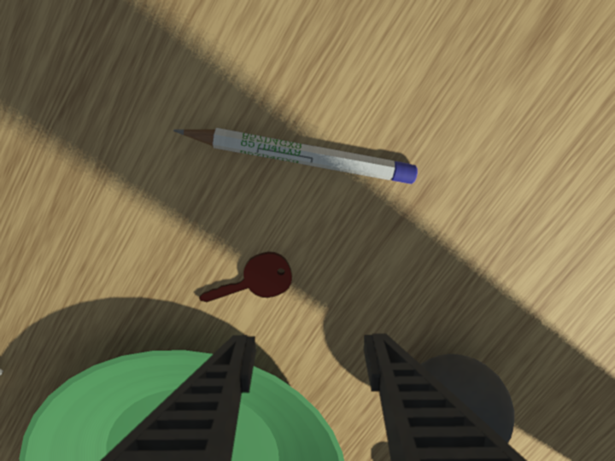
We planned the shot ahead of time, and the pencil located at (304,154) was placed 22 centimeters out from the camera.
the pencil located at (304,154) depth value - 22 centimeters
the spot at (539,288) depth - 25.6 centimeters
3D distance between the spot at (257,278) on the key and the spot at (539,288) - 14.8 centimeters
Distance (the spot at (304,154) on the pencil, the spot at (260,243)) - 5.3 centimeters
